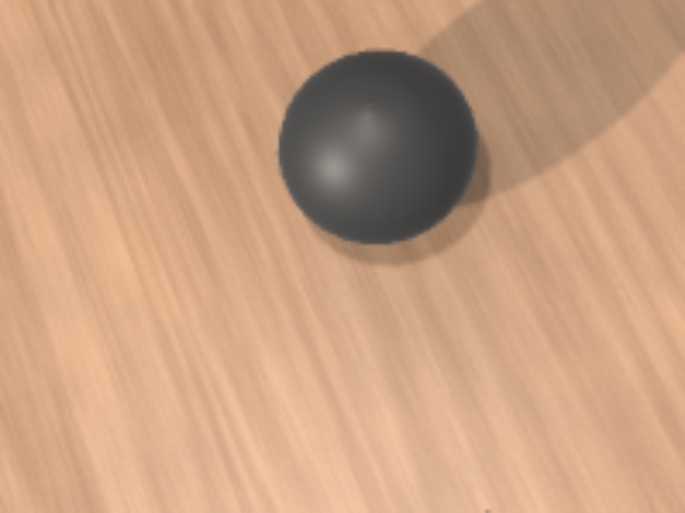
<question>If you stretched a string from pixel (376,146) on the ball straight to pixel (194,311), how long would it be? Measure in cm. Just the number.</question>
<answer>6.1</answer>
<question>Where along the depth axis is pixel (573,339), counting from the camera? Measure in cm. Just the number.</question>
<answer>27.7</answer>
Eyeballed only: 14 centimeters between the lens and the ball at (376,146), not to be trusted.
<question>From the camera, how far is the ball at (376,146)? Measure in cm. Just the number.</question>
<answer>25.3</answer>
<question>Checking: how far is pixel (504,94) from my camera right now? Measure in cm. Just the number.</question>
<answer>29.5</answer>
